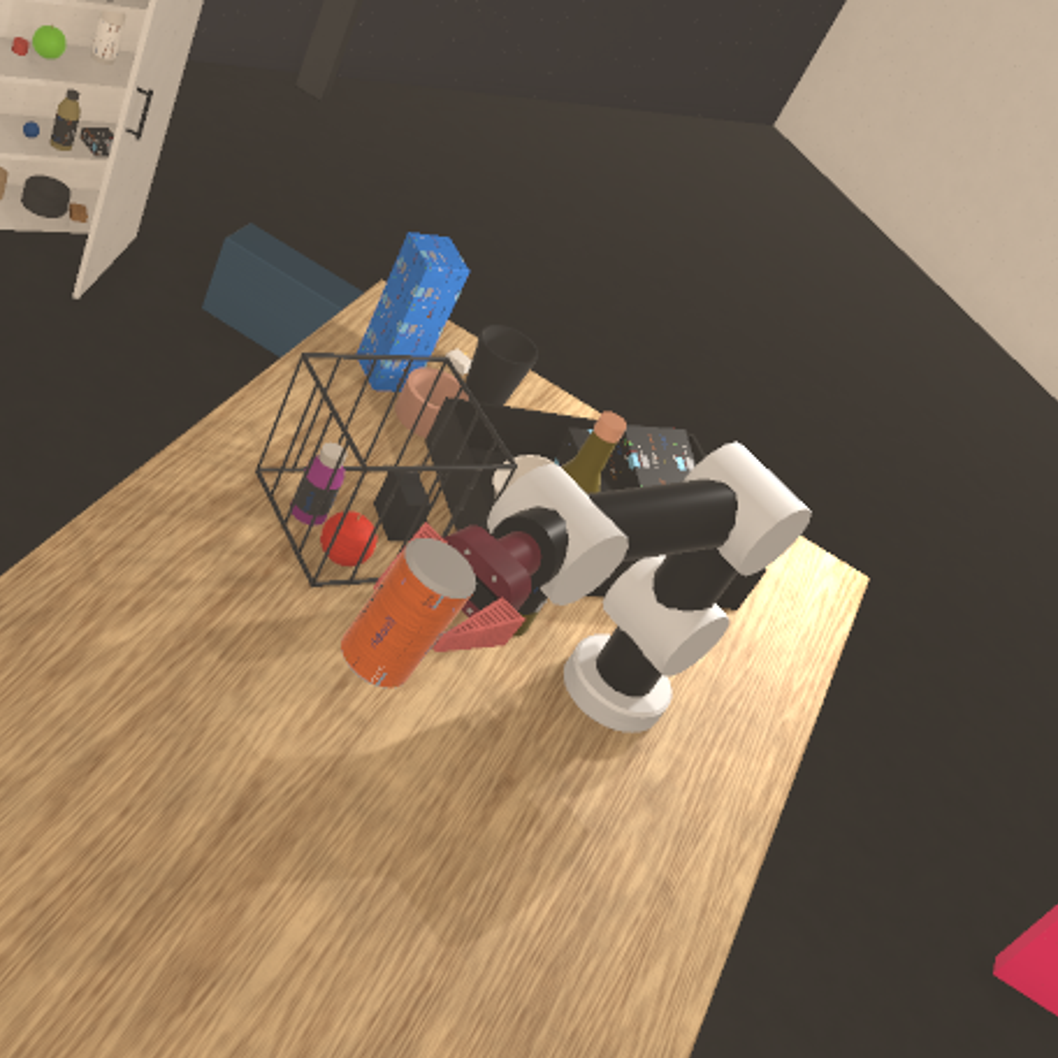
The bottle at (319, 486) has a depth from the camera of 168.8 cm.
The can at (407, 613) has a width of 6 cm.
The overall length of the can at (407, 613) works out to 13 cm.
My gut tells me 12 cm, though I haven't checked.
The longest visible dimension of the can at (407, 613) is 13 cm.
